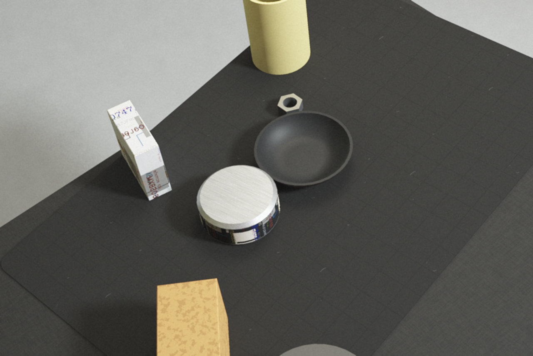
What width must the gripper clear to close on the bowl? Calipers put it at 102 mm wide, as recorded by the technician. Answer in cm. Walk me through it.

True span ≈ 10.2 cm, as given
No estimate is needed, so the answer is 10.2 cm.
